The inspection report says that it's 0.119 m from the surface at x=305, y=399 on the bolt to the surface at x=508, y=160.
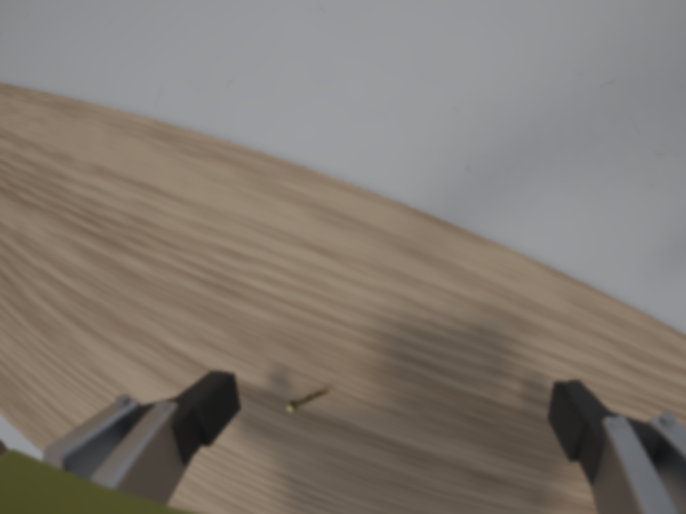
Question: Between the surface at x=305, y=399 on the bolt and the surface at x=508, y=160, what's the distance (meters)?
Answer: 0.119

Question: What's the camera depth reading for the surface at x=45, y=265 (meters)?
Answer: 0.18

